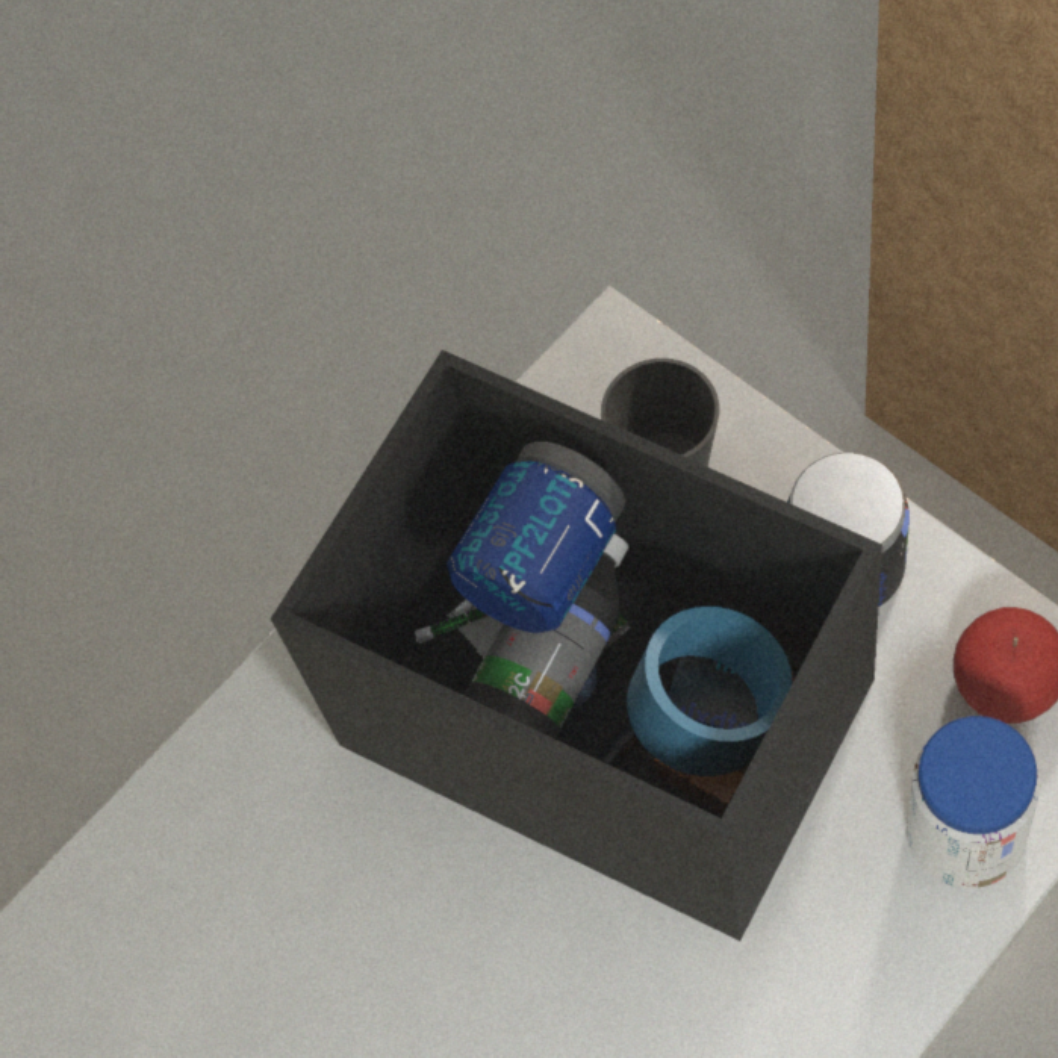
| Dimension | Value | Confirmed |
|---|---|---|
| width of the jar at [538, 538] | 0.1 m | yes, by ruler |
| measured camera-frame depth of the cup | 2.16 m |
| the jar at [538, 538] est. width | 0.1 m |
